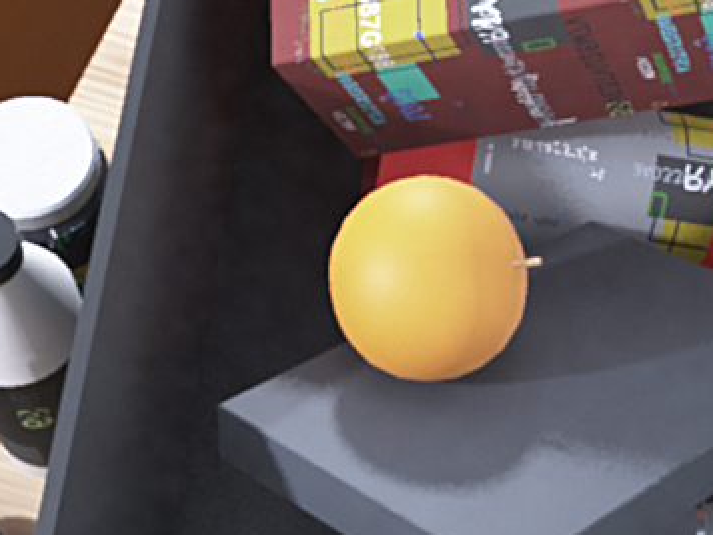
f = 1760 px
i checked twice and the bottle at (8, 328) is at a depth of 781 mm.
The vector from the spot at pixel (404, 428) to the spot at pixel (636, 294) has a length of 157 mm.
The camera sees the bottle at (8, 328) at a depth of 781 mm.
